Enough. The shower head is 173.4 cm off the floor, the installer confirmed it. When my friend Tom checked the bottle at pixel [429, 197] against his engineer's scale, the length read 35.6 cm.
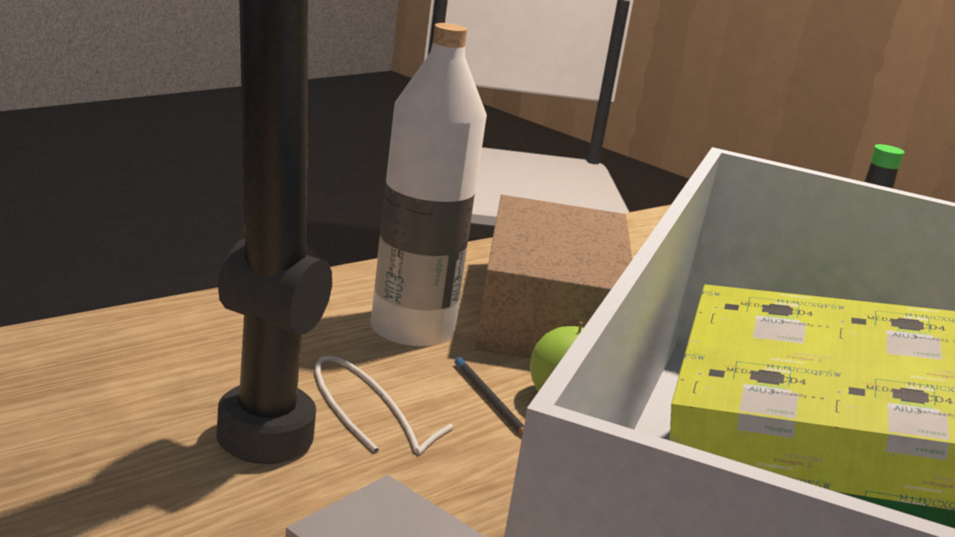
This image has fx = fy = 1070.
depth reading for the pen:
111.5 cm
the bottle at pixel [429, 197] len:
35.6 cm
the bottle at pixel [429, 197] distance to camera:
114.2 cm
